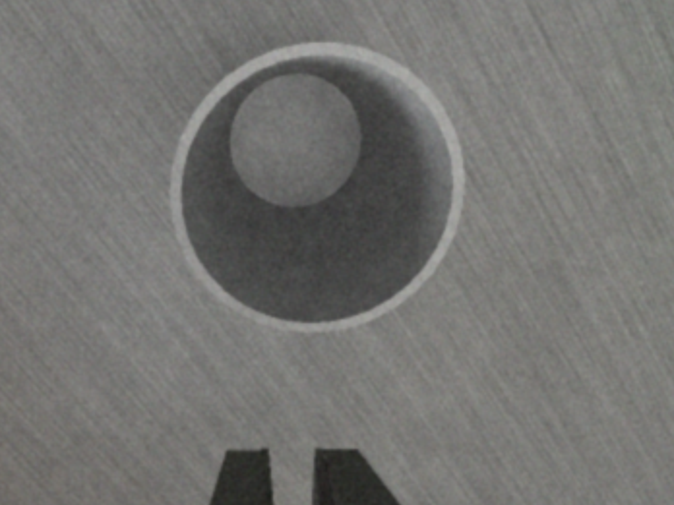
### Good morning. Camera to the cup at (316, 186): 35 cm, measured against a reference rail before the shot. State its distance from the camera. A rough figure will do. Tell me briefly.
The distance from the camera to the cup at (316, 186) is 35 cm.

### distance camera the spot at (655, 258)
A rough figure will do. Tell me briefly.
The range from the camera to the spot at (655, 258) is 39 cm.

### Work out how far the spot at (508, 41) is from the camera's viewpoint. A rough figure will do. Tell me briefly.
The spot at (508, 41) has a depth from the camera of 35 cm.

